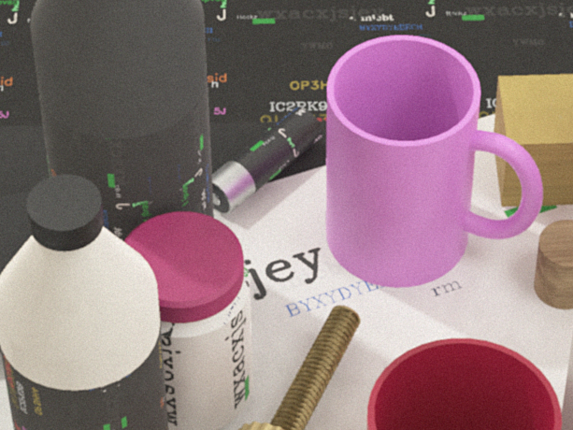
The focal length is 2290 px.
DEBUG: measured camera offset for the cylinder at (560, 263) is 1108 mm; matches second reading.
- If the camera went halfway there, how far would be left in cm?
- Going by the figure you gave, it's 55.4cm.
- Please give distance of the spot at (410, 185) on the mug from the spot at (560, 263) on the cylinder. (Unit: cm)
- 8.6cm
